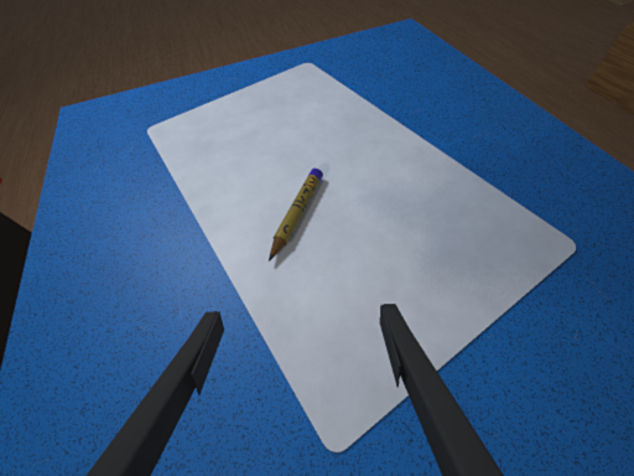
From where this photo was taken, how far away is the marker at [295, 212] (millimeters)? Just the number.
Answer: 294
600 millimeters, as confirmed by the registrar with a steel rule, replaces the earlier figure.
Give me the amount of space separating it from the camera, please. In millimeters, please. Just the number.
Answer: 600
